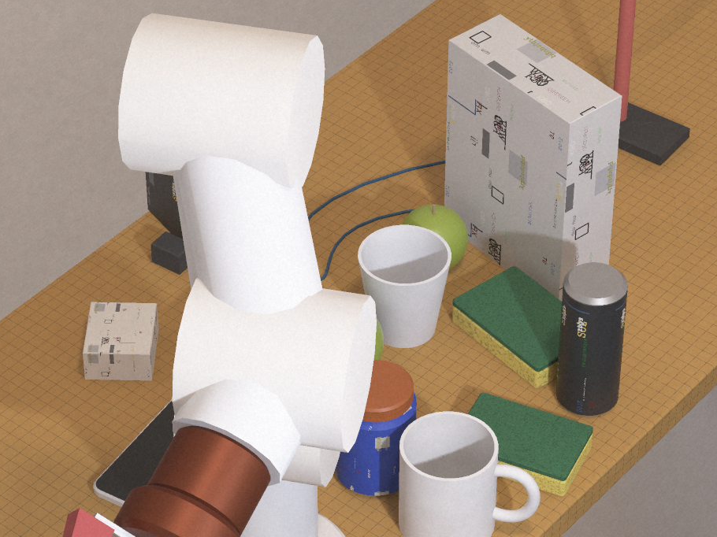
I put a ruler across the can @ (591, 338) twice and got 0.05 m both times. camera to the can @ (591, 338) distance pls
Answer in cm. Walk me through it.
Real span = 5.0 cm (as stated)
Opposite edges: (559, 337), (622, 341)
Span in pixels = sqrt((622 - 559)**2 + (341 - 337)**2) = 63 px
Focal length ~ 2720 px
Depth = focal length * real span / span in pixels = 2720 * 5.0 / 63 = 215.9 cm
